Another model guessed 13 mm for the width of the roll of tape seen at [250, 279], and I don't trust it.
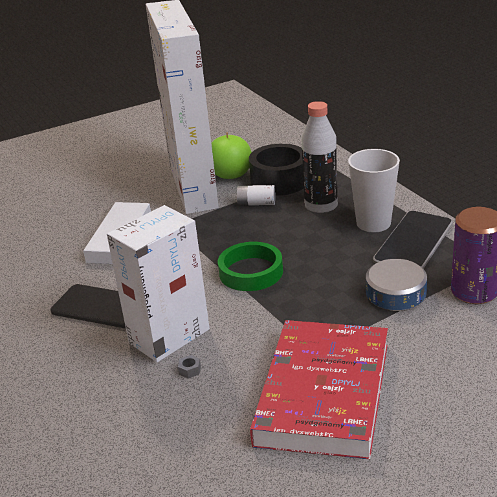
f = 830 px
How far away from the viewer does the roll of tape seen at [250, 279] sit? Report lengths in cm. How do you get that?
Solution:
Real size: about 9.3 cm
Edge pixels: (218, 266), (282, 266)
Apparent size = 282 - 218 = 64 px
Depth = focal length * real size / apparent size = 830 * 9.3 / 64 = 120.6 cm
